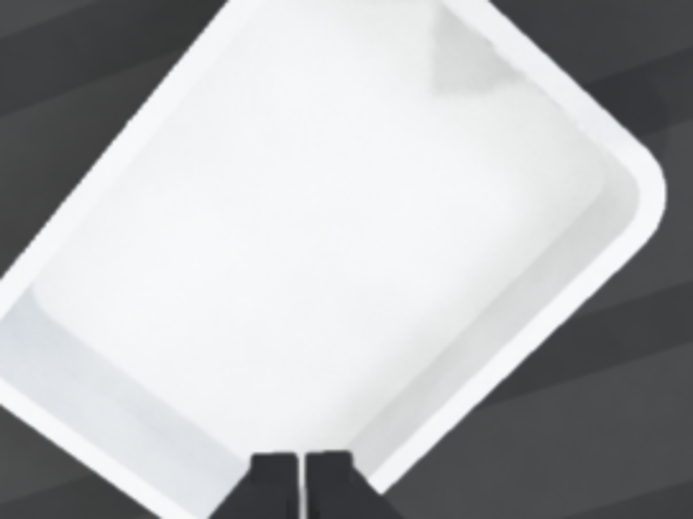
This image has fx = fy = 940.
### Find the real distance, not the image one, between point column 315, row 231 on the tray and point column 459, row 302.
4.2 centimetres

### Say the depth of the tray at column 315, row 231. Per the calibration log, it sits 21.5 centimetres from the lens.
21.5 centimetres

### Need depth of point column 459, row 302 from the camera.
22.3 centimetres

